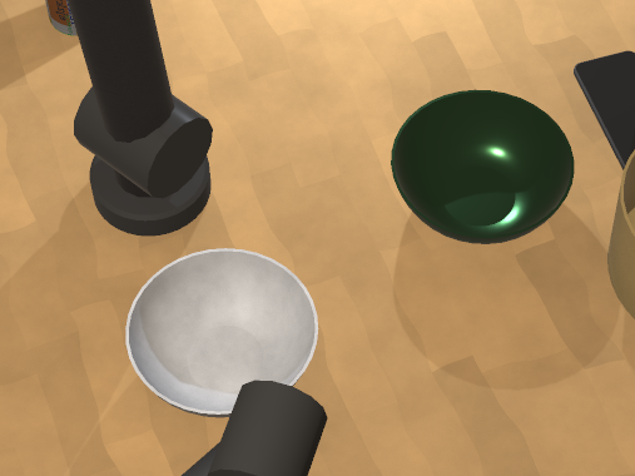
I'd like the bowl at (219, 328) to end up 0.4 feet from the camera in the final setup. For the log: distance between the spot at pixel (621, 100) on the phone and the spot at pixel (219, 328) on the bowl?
1.6 feet.
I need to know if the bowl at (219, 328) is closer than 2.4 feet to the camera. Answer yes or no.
No.
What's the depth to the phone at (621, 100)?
5.8 feet.
